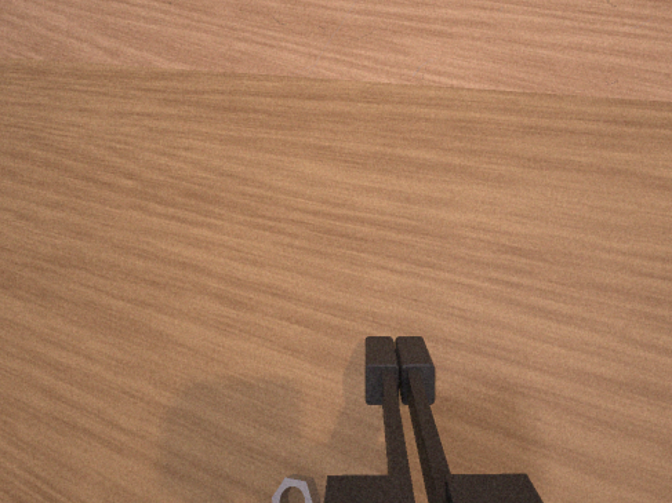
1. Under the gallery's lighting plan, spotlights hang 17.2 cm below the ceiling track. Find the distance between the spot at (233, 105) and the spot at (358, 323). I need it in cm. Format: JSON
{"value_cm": 13.3}
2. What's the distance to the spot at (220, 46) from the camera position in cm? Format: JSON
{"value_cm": 23}
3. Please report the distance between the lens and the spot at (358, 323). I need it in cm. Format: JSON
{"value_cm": 15.5}
